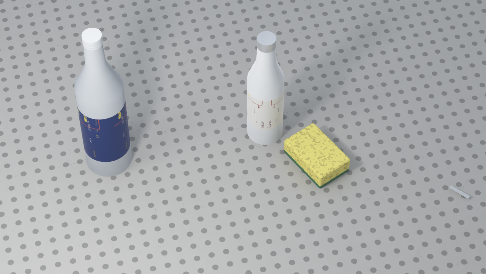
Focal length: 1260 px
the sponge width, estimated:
7 centimetres
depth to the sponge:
206 centimetres
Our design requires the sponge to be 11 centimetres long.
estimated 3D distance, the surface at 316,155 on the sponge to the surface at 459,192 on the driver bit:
24 centimetres
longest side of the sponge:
10 centimetres
